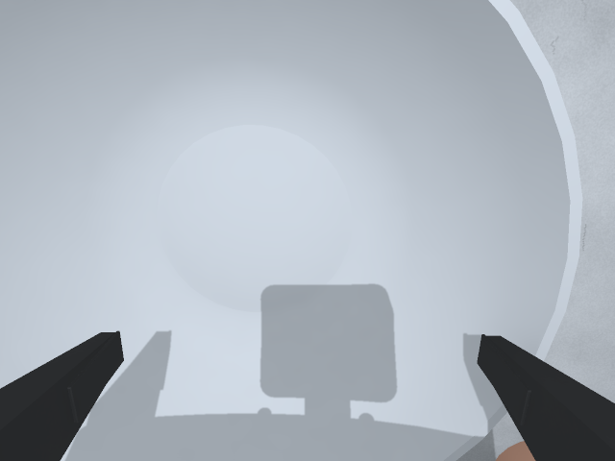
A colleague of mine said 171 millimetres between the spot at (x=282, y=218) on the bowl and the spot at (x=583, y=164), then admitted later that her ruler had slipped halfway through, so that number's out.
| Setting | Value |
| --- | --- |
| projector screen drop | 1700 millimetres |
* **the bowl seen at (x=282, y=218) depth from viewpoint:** 144 millimetres
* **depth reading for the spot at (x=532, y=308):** 106 millimetres
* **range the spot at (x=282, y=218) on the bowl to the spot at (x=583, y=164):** 117 millimetres
